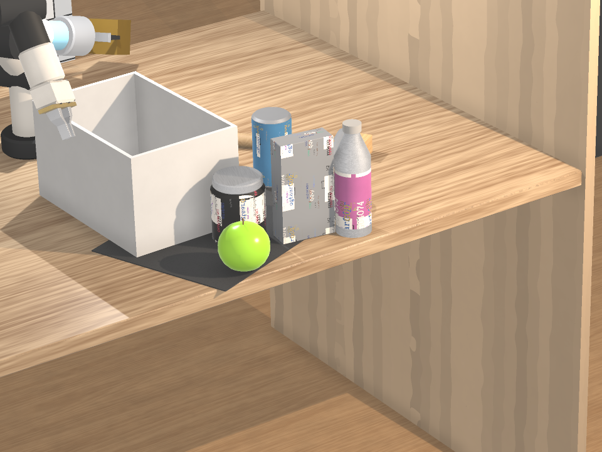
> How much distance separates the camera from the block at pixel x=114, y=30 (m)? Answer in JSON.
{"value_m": 4.3}
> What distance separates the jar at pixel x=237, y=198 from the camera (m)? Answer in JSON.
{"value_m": 3.7}
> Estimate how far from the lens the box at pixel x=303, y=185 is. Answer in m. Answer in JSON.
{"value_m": 3.8}
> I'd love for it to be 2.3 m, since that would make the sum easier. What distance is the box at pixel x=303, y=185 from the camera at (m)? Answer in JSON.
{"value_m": 3.8}
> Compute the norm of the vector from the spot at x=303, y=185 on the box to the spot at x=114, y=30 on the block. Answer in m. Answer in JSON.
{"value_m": 0.7}
